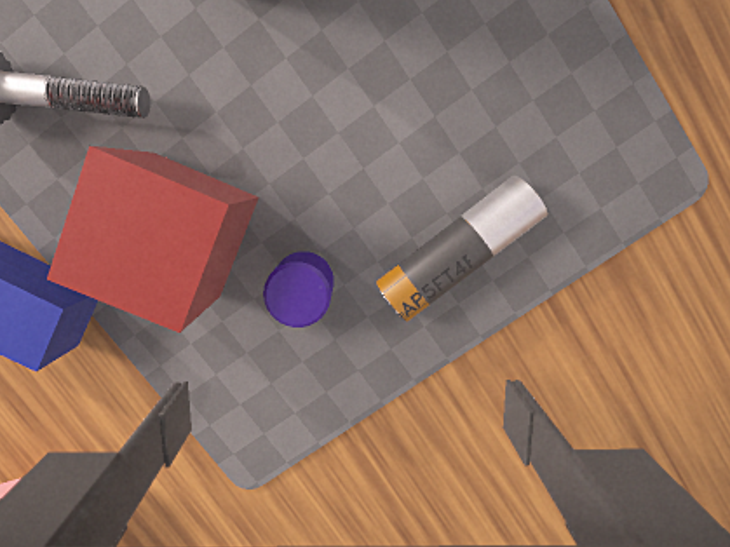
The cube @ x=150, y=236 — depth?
About 14.9 cm.
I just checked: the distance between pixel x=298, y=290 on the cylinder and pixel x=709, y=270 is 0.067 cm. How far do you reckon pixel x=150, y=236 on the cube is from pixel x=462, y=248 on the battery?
Looks like 11.2 cm.
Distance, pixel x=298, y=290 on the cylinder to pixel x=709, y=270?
0.067 cm can't be right. It looks like about 17.8 cm.
